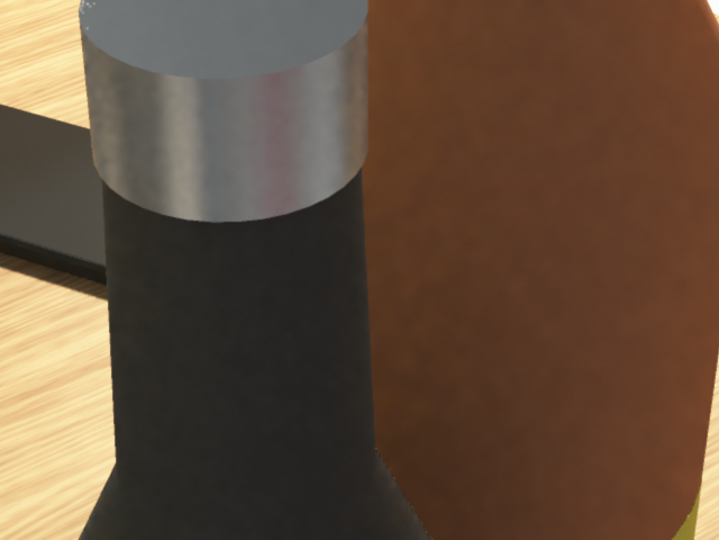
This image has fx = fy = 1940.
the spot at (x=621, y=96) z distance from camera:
288 mm.
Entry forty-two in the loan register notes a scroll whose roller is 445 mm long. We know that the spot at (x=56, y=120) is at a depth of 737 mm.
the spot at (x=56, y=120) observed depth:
737 mm.
